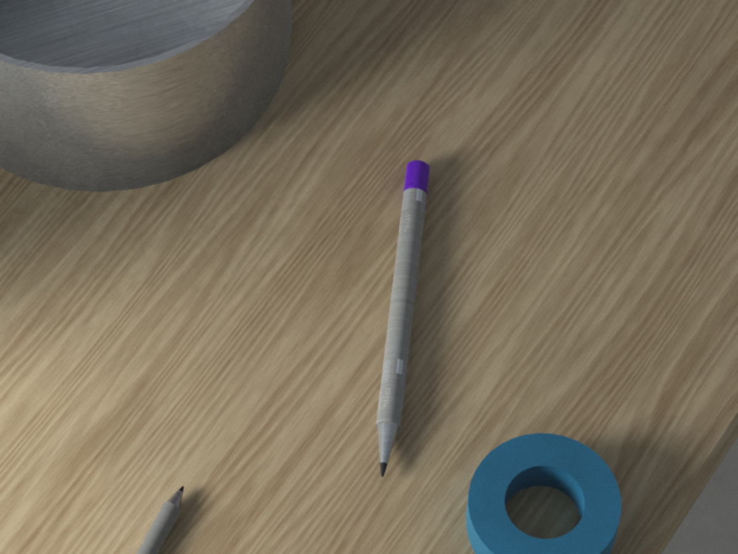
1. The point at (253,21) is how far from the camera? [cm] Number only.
109.2
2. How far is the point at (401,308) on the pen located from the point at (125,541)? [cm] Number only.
15.2
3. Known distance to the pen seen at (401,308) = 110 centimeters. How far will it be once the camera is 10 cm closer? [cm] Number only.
100
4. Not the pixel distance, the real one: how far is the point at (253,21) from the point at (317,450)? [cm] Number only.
17.8
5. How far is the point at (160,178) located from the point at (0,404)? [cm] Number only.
12.4
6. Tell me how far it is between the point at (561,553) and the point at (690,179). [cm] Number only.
19.6
